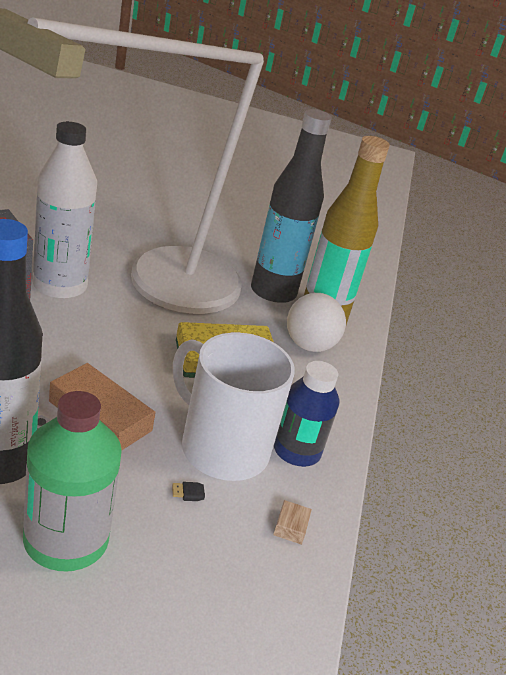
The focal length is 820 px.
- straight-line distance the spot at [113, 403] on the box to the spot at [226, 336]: 0.124 metres
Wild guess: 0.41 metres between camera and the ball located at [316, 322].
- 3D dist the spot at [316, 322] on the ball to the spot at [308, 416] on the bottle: 0.174 metres
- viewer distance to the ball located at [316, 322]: 0.902 metres
